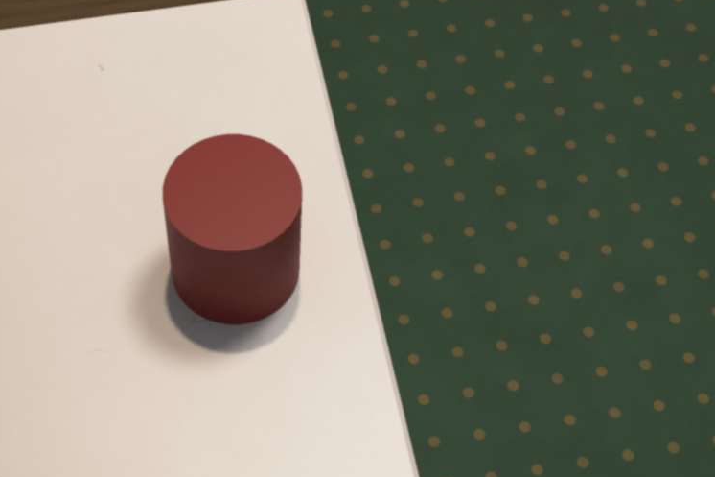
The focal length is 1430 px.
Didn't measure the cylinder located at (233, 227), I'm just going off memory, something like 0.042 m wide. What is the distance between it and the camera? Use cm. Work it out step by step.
Physical size: about 4.3 cm
Endpoints: (166, 229), (300, 229)
Size in pixels = 300 - 166 = 134 px
Distance from the camera = focal length * physical size / size in pixels = 1430 * 4.3 / 134 = 45.9 cm
